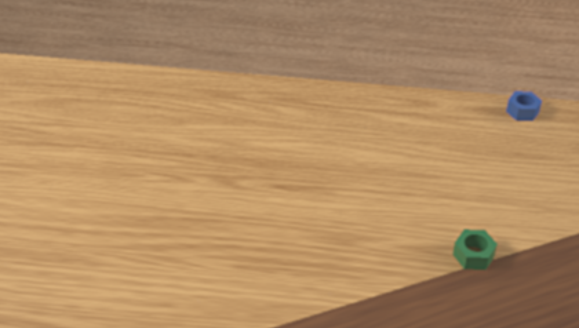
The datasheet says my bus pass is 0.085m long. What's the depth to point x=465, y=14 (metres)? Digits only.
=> 2.028
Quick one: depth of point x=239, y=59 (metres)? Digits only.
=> 1.887
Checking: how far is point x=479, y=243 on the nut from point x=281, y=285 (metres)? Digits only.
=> 0.104
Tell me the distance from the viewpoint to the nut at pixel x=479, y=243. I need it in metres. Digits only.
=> 0.334
